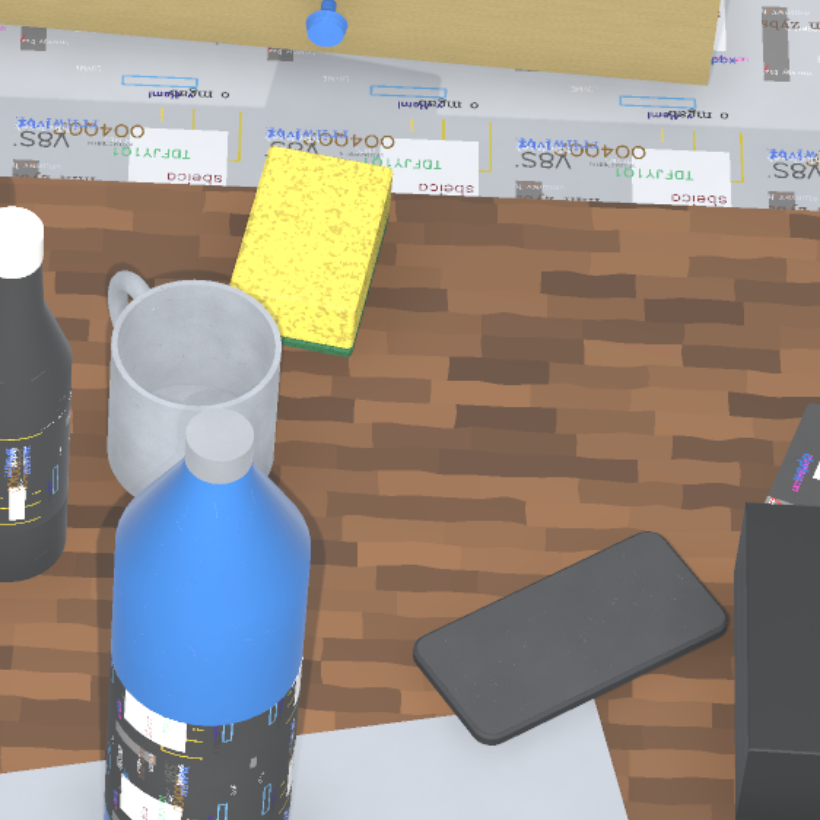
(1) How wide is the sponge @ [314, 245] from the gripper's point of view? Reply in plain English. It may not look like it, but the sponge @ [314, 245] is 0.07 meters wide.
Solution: Using the given value, 0.07 meters.
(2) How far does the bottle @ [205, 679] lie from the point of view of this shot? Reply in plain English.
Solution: The depth is 2.81 meters.
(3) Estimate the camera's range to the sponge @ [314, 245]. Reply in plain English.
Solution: Depth: 3.18 meters.
